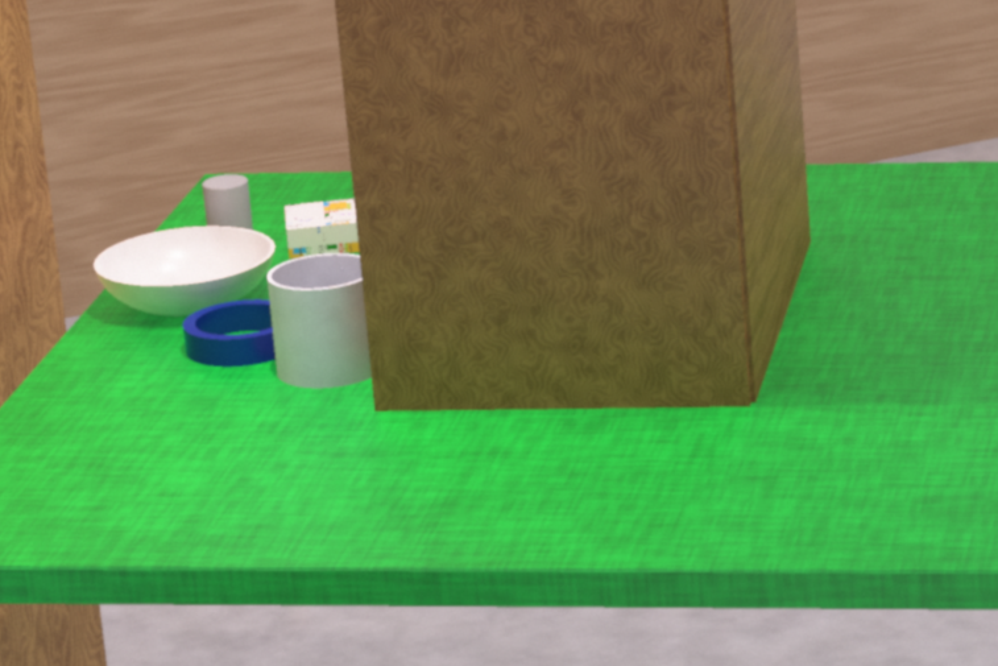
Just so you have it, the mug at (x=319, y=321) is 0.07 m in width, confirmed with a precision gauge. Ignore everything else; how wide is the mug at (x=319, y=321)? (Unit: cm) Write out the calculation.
True size ≈ 7.0 cm (given)
There's nothing to calculate: the width is 7.0 cm.
